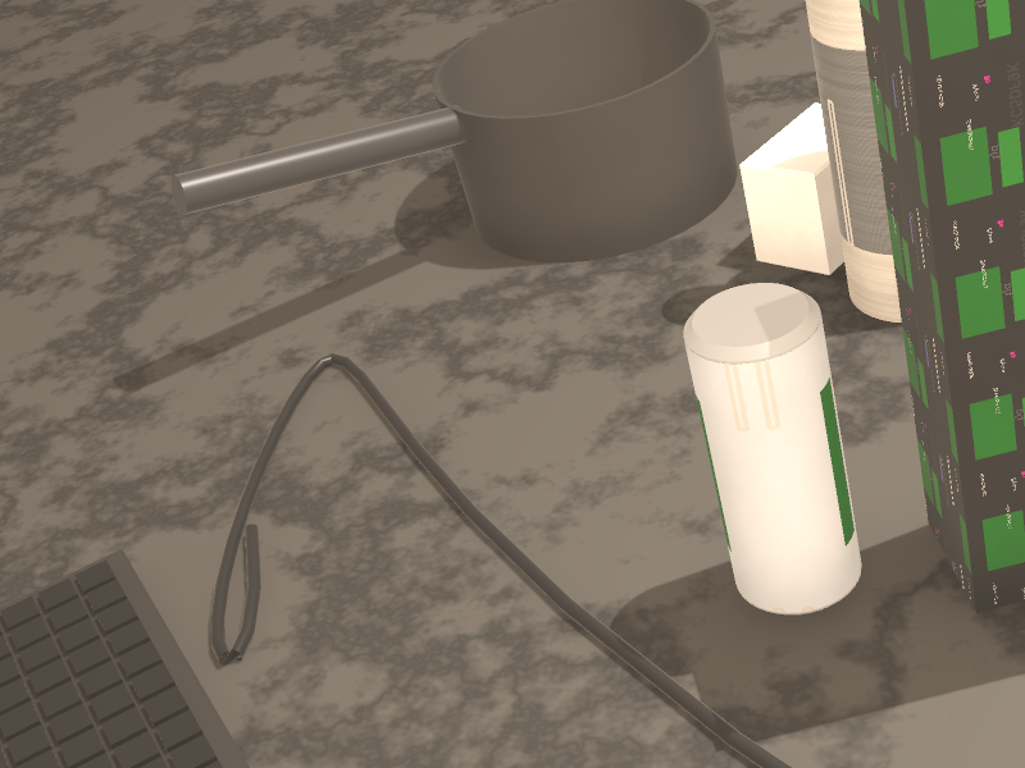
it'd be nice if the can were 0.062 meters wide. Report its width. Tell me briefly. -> My estimate is 0.051 meters.
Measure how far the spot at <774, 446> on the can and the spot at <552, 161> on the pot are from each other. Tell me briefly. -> They're about 0.35 meters apart.
